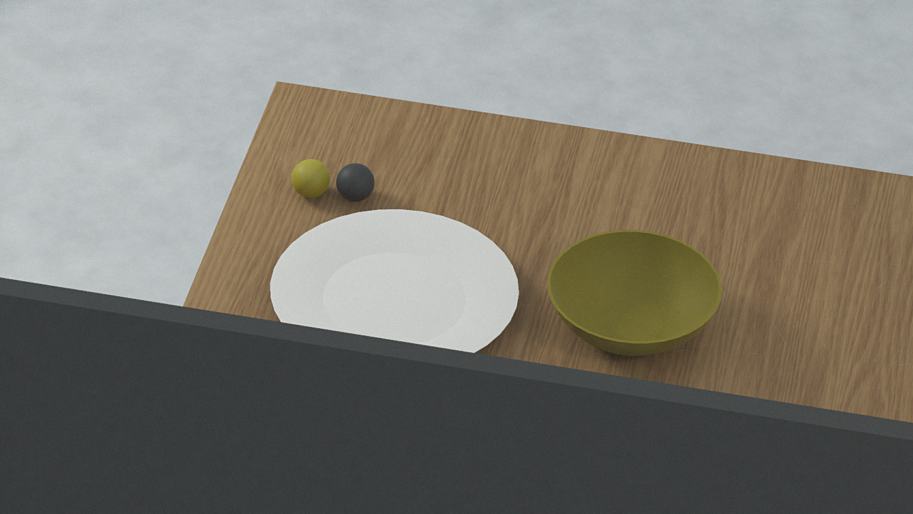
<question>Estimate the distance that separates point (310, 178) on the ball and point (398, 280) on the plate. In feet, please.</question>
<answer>0.5 feet.</answer>
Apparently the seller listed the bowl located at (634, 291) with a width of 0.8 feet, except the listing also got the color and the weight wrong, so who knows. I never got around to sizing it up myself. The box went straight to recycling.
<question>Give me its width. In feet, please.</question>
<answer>0.6 feet.</answer>
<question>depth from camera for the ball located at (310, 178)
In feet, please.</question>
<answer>12 feet.</answer>
